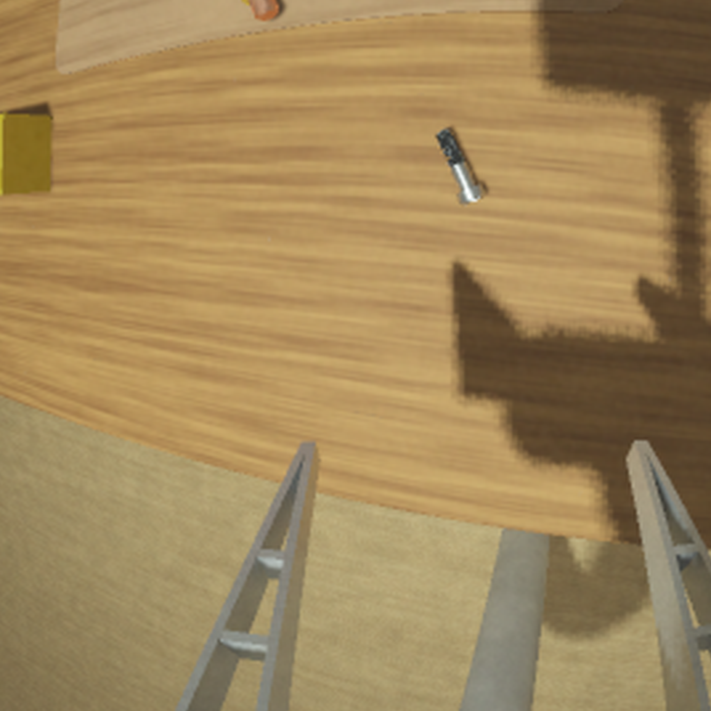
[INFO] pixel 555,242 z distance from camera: 230 mm.
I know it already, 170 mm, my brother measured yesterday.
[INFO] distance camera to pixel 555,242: 170 mm.
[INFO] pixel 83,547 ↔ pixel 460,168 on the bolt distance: 1407 mm.
